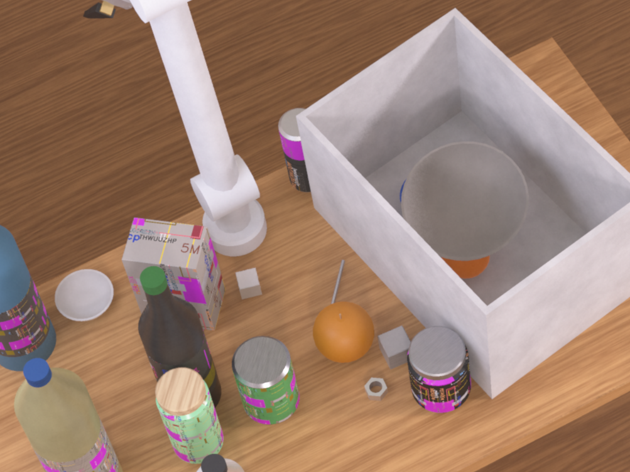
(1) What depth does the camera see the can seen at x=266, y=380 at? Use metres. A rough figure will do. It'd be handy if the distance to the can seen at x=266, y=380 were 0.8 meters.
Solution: 2.5
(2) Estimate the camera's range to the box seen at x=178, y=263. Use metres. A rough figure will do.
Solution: 2.6
